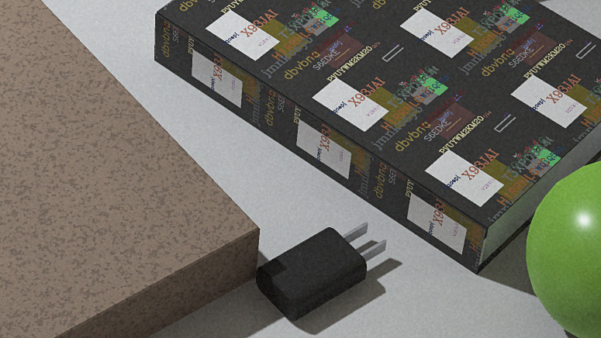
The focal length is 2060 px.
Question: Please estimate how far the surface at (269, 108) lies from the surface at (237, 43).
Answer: 35 millimeters

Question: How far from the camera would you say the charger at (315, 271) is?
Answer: 894 millimeters

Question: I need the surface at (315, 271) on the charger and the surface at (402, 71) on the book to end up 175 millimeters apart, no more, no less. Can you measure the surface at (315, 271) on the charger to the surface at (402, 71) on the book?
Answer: 117 millimeters

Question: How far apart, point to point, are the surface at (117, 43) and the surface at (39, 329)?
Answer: 206 millimeters

